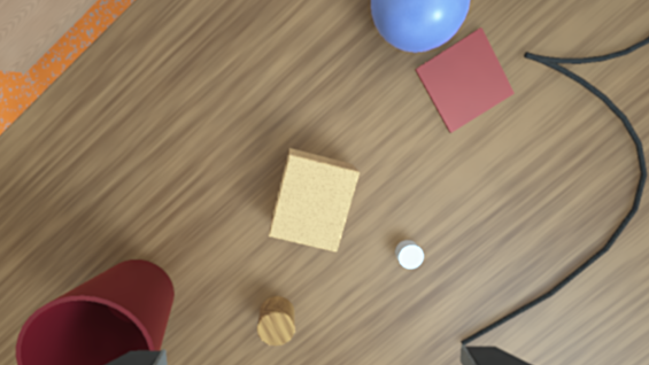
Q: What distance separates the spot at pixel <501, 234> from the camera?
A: 36.7 cm
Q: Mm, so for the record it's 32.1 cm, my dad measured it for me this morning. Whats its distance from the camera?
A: 32.1 cm
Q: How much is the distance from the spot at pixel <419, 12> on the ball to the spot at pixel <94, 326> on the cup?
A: 29.5 cm
